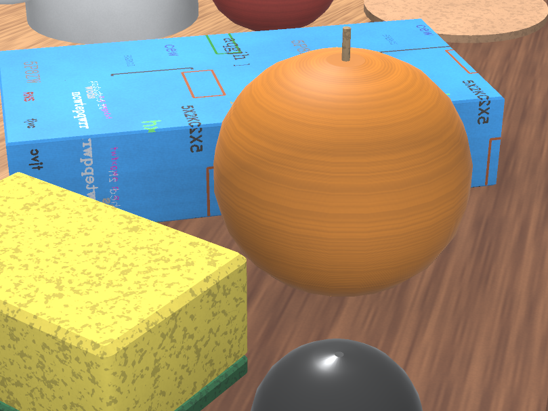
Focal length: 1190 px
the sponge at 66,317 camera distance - 299 mm
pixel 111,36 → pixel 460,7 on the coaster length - 182 mm
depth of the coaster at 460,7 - 623 mm
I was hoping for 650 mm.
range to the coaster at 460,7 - 623 mm
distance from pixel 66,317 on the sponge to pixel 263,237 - 75 mm
